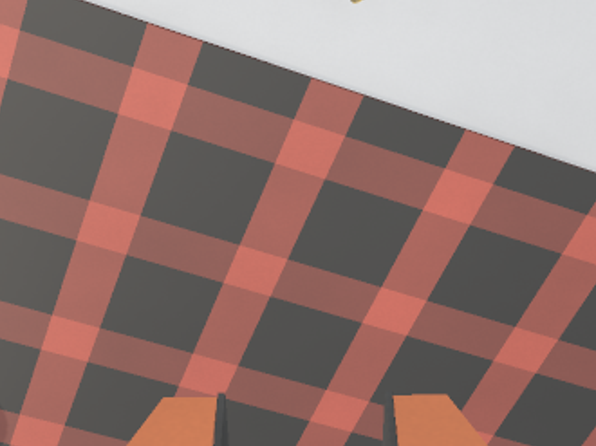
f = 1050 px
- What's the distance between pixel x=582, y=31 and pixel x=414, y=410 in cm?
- 13.9 centimeters
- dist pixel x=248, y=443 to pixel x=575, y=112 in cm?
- 13.8 centimeters
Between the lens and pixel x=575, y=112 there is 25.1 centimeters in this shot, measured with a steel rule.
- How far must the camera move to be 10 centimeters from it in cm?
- 15.1 centimeters
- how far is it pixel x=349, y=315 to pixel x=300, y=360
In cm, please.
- 2.1 centimeters
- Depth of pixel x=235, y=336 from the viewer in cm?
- 29 centimeters
